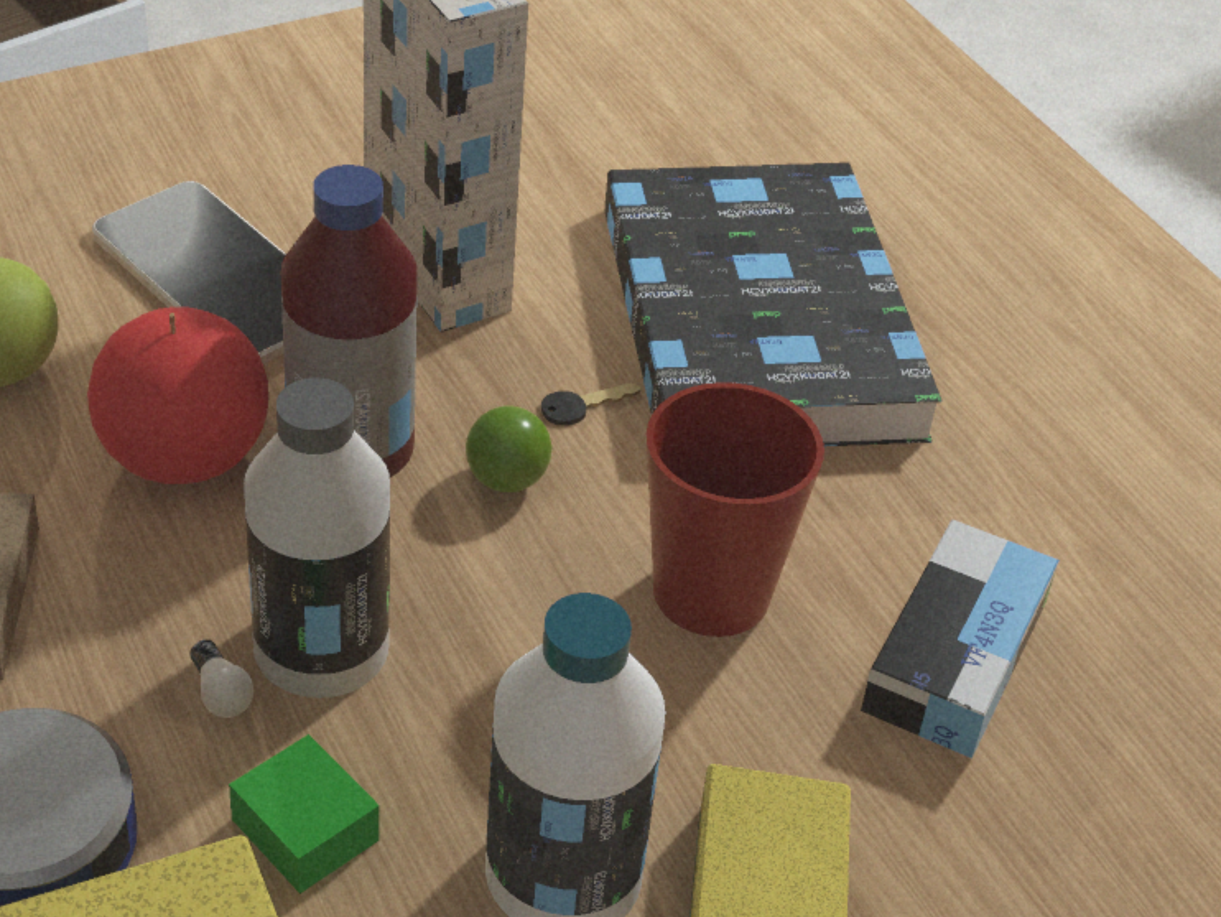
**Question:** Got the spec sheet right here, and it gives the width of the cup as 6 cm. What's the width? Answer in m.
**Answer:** 0.06 metres

